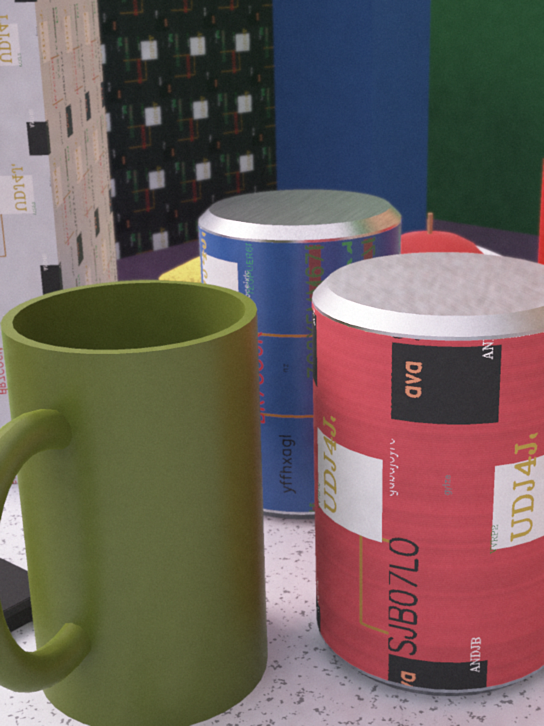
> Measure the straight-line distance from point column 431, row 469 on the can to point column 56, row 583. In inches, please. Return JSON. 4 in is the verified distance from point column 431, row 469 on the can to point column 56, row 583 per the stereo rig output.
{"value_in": 4}
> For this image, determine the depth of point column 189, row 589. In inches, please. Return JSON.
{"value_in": 11.3}
